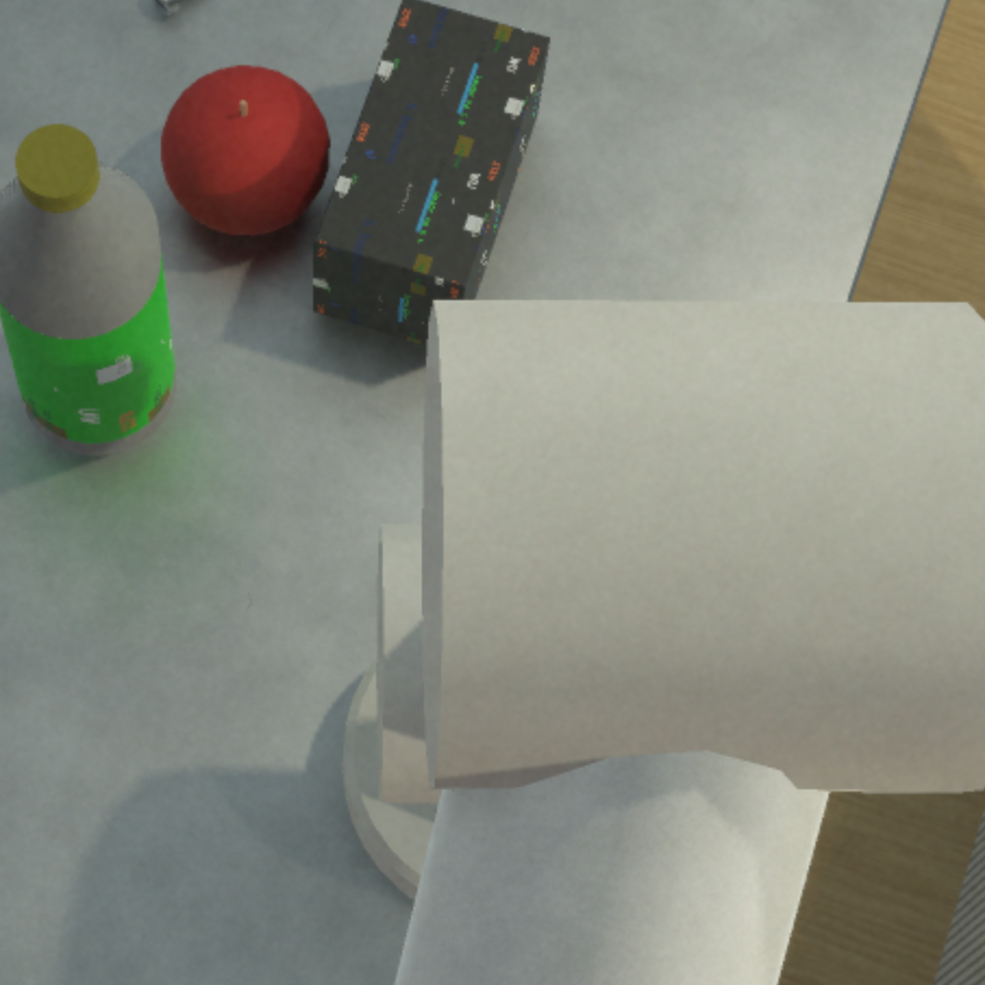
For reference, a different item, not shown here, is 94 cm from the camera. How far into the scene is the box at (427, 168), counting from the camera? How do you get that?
Physical size: about 14.2 cm
Edge pixels: (375, 329), (479, 17)
Apparent size = sqrt((479 - 375)^2 + (329 - 17)^2) = 329 px
Focal length: about 2740 px
Depth = focal length * physical size / apparent size = 2740 * 14.2 / 329 = 118.3 cm
